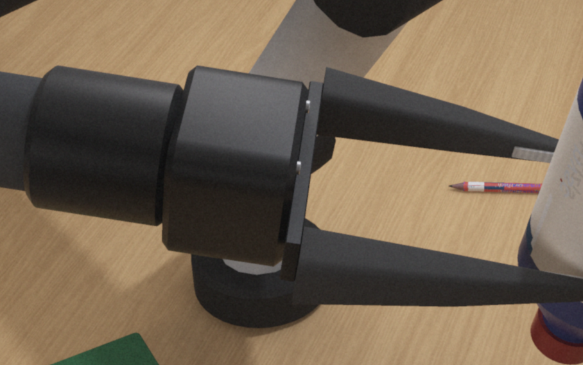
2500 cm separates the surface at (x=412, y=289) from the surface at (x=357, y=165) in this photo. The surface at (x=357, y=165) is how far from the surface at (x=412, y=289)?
It looks closer to 54 cm, so I'd double-check that 2500 cm.
